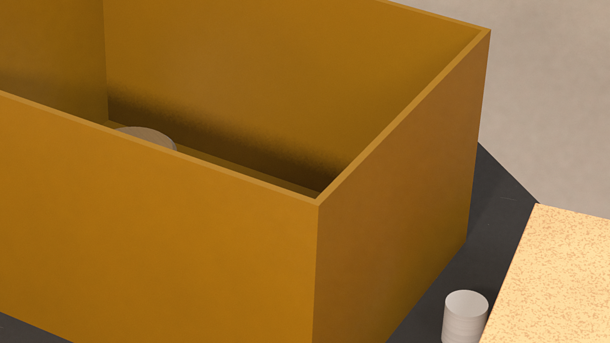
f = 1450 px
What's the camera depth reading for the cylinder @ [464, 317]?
The cylinder @ [464, 317] sits 1179 mm from the camera.
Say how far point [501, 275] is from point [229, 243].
Measured point to point, point [501, 275] and point [229, 243] are 336 mm apart.
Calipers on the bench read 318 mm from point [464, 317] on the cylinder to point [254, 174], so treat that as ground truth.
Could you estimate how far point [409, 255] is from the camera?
In camera coordinates, point [409, 255] has a depth of 1232 mm.
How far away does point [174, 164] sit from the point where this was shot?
Seen from the camera, point [174, 164] lies at a depth of 1068 mm.
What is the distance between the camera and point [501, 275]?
Measured from the camera, point [501, 275] is 1329 mm away.
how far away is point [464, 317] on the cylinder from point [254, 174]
The Euclidean distance from point [464, 317] on the cylinder to point [254, 174] measures 318 mm.
